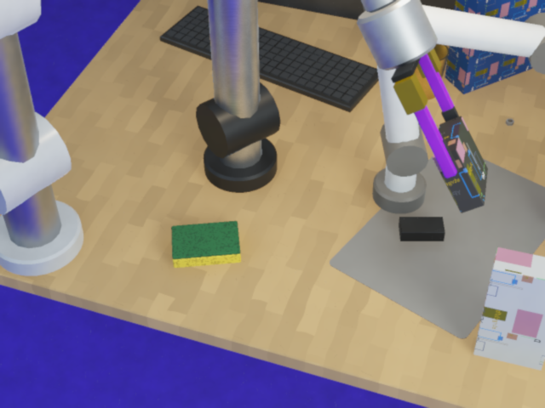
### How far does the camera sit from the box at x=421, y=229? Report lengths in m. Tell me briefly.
1.48 metres.

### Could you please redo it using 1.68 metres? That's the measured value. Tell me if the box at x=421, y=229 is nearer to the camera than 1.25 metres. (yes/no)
no

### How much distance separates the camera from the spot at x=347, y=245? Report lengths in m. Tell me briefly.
1.69 metres.

